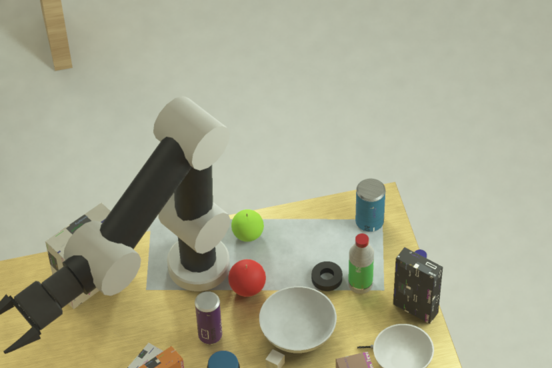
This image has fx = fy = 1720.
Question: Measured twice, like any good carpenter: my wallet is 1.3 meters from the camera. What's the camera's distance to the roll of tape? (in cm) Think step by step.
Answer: Physical size ≈ 6.9 cm
Edges: (311, 276), (342, 276)
Apparent size = 342 − 311 = 31 px
Depth = focal length × physical size / apparent size = 1720 × 6.9 / 31 = 382.8 cm
